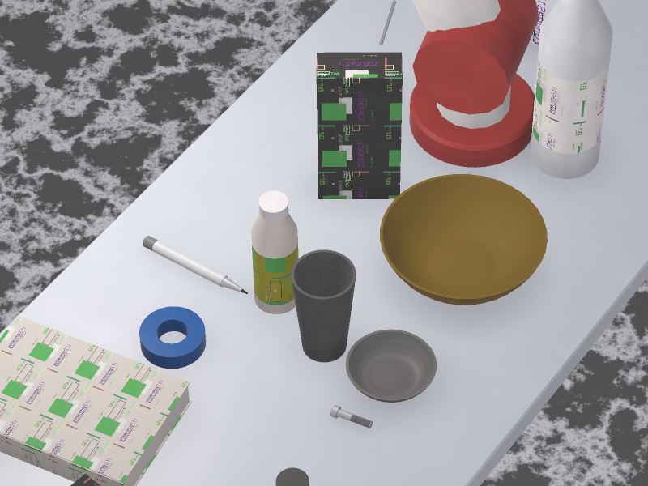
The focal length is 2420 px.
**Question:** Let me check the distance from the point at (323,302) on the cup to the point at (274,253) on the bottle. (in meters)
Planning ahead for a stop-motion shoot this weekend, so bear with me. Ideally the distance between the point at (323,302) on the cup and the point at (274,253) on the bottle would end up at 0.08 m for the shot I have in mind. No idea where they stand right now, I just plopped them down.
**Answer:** About 0.09 m.

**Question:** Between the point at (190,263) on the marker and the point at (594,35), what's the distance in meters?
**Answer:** About 0.49 m.

